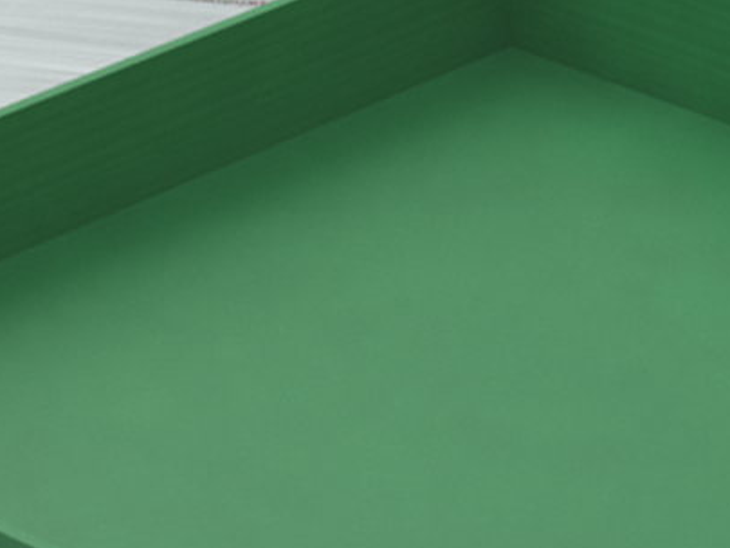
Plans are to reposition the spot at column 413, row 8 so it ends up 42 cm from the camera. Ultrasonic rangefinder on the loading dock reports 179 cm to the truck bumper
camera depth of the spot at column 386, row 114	95 cm
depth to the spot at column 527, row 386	86 cm
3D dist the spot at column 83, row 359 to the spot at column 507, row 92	12 cm
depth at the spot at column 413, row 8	95 cm
